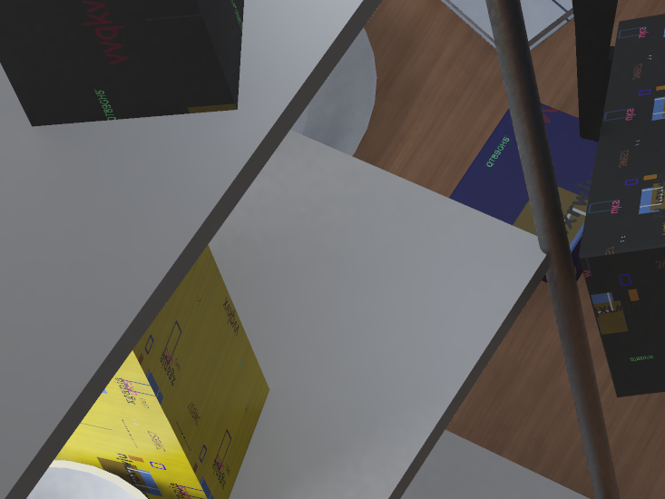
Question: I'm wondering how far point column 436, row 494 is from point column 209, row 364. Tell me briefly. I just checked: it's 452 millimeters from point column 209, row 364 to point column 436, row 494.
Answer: From what you told me, 452 millimeters.

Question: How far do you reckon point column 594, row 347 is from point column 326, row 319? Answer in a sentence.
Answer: I get 405 millimeters.

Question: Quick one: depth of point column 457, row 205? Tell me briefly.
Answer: 1427 millimeters.

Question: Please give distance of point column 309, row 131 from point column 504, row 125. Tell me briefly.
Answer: 158 millimeters

